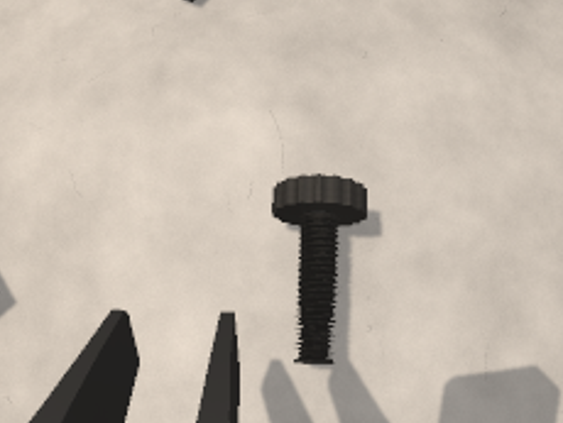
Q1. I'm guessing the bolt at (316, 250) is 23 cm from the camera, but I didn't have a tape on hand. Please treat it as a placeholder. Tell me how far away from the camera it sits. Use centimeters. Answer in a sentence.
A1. The bolt at (316, 250) is at a depth of 17.6 cm.

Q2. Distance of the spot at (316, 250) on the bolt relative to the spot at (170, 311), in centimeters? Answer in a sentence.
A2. A string stretched from the spot at (316, 250) on the bolt to the spot at (170, 311) would measure 6.9 cm.

